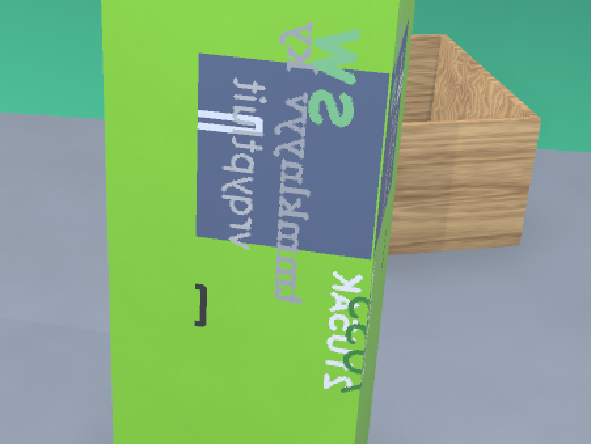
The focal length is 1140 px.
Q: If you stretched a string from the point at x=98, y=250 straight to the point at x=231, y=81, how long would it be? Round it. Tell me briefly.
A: Just about 0.27 m.
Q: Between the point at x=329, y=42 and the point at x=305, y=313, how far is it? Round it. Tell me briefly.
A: My estimate is 0.08 m.
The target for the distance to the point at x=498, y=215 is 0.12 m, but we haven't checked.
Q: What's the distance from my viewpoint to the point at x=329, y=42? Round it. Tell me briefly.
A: Looks like 0.27 m.
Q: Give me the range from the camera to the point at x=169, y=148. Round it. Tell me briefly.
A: I'd estimate 0.29 m.
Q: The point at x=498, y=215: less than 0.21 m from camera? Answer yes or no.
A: No.
